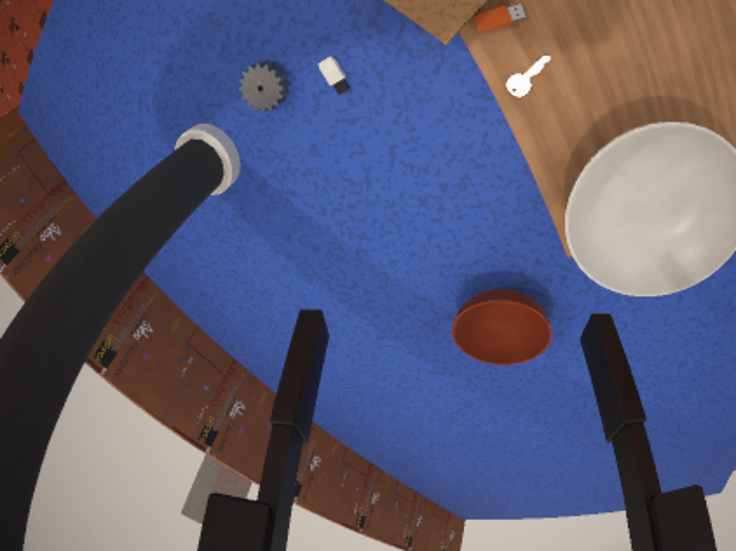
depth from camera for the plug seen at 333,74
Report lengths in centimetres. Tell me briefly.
Maybe 32.8 cm.
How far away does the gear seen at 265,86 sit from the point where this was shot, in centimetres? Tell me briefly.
That's 34.3 cm.
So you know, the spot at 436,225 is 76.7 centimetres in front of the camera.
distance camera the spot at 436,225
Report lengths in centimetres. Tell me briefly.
I'll go with the given 76.7 cm.
